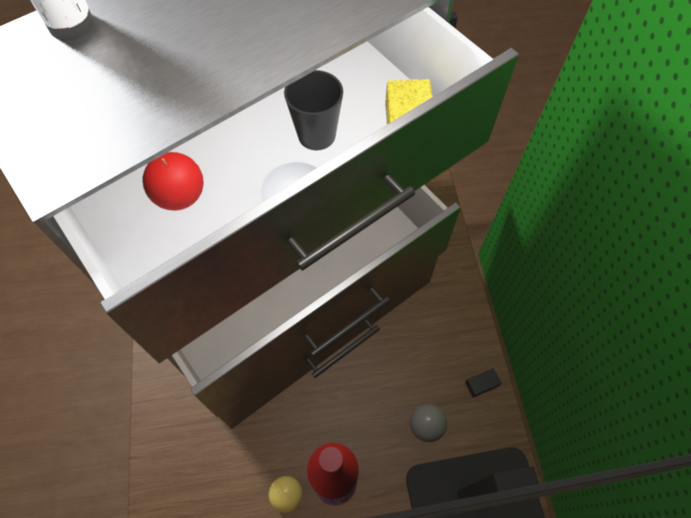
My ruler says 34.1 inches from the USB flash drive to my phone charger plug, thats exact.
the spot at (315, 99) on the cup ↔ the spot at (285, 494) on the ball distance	24.9 inches
